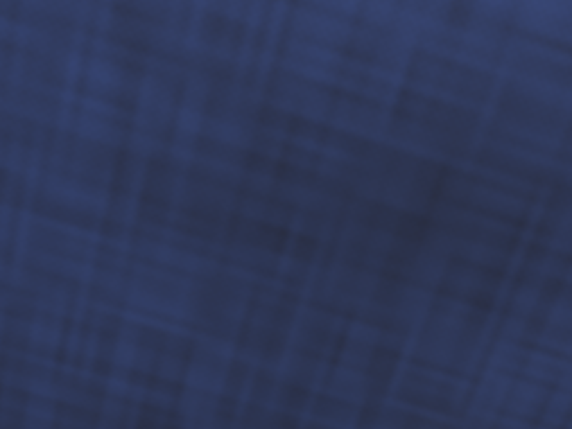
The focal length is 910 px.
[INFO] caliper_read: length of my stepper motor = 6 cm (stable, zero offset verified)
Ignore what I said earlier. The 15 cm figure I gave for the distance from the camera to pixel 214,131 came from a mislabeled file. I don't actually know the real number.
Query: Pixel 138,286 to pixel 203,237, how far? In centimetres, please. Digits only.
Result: 1.3
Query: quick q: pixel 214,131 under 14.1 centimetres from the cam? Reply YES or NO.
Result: YES
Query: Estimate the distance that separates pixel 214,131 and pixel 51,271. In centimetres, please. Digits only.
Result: 3.3
